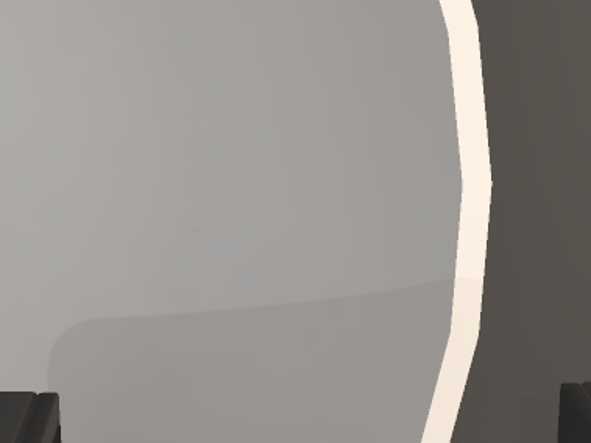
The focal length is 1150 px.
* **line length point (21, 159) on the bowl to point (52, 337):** 2.5 centimetres
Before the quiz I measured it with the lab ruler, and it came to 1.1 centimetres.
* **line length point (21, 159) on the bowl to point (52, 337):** 1.1 centimetres
